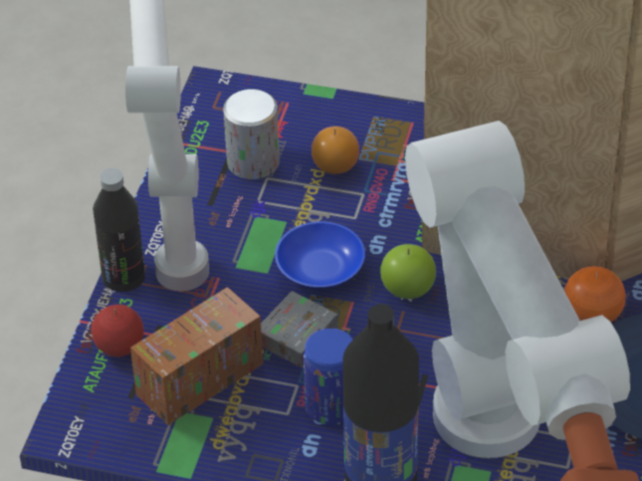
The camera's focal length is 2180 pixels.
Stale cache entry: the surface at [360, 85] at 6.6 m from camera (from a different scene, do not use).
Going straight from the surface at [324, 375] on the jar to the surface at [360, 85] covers 1.8 m.
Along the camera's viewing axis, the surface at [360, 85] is 4.4 m out.
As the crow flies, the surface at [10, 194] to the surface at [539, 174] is 1.7 m.
